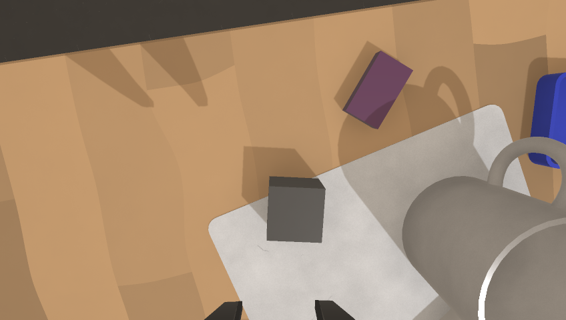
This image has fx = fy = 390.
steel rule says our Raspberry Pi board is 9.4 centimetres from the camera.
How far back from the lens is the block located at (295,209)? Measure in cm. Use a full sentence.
The distance from the camera to the block located at (295,209) is 25.8 centimetres.
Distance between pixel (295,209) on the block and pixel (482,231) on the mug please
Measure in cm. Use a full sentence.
Measured point to point, pixel (295,209) on the block and pixel (482,231) on the mug are 11.2 centimetres apart.
